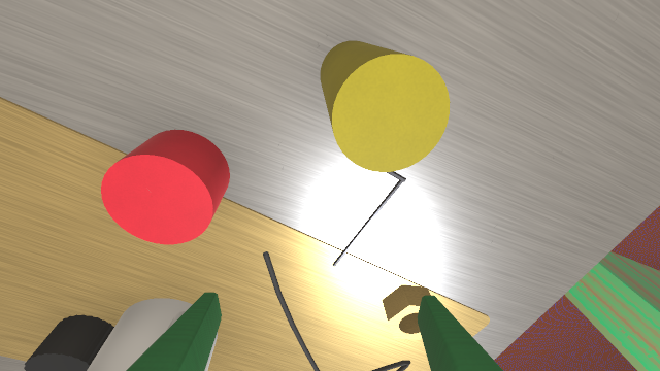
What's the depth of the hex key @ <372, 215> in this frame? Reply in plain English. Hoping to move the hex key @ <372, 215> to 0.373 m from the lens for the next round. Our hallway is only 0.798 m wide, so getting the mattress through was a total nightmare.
Looks like 0.204 m.
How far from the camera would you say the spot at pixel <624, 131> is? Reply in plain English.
0.191 m.
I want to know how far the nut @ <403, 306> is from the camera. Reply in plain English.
The camera is 0.226 m from the nut @ <403, 306>.
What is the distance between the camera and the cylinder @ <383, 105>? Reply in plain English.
Looks like 0.085 m.
